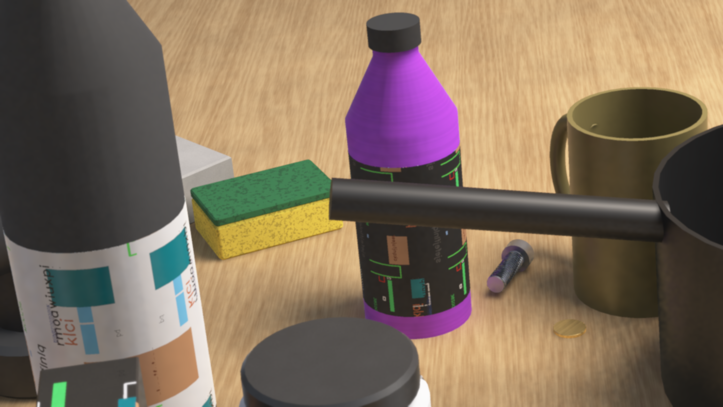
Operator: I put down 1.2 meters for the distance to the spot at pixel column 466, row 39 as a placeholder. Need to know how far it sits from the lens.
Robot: 1.41 meters.
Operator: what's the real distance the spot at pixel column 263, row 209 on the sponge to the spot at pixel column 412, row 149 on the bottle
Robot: 0.19 meters.
